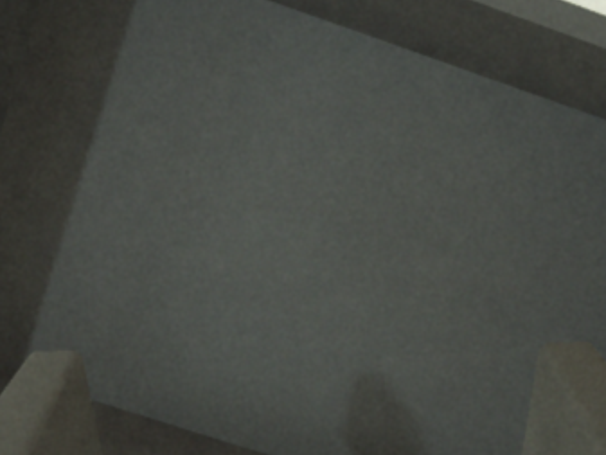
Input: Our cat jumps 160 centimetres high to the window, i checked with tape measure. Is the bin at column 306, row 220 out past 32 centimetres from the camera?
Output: No.
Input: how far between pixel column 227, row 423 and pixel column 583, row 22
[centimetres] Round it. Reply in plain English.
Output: Straight-line distance, pixel column 227, row 423 to pixel column 583, row 22: 15 centimetres.
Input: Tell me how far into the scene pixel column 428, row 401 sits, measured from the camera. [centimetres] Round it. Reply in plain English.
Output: In camera coordinates, pixel column 428, row 401 has a depth of 23 centimetres.
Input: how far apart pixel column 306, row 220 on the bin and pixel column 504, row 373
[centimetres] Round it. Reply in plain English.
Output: Taking depth into account, pixel column 306, row 220 on the bin and pixel column 504, row 373 are 8 centimetres apart.
